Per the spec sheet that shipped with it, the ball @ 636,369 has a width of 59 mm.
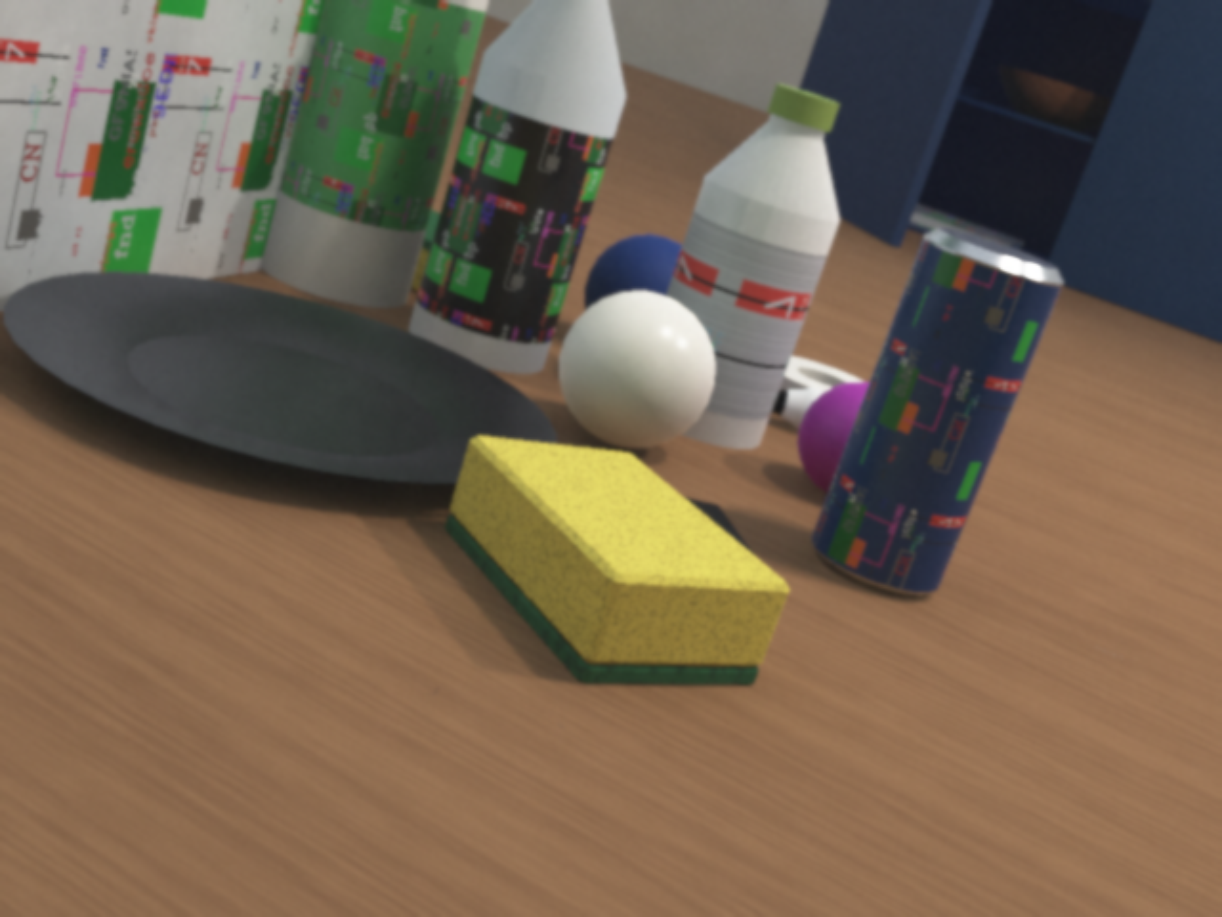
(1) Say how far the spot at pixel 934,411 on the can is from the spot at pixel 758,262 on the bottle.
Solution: approx. 138 mm
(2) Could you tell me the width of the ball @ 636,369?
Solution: 59 mm
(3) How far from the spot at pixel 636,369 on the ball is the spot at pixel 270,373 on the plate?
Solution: approx. 133 mm
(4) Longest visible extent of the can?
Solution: approx. 124 mm
